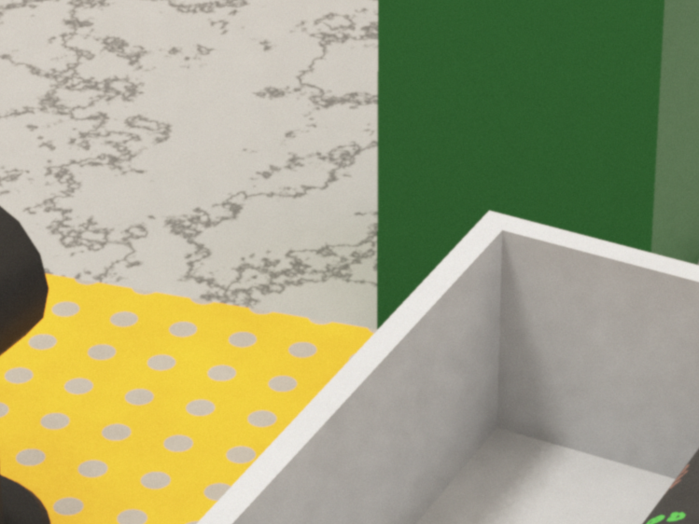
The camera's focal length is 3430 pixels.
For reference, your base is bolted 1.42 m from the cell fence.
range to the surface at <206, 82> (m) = 3.78
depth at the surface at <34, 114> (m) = 3.72
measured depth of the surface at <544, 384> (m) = 1.7
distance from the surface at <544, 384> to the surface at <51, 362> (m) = 0.27
